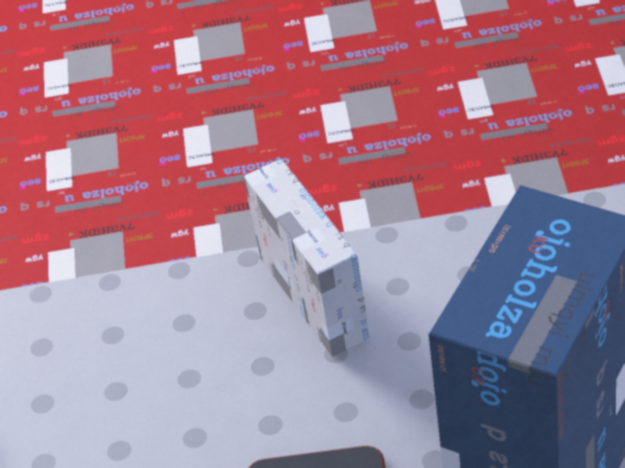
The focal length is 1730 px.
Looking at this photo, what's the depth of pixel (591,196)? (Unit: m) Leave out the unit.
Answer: 1.044
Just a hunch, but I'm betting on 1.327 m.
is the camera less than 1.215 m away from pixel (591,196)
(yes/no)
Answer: Yes
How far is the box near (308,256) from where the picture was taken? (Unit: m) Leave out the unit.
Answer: 0.939
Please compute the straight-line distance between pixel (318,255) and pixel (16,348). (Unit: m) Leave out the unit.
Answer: 0.201
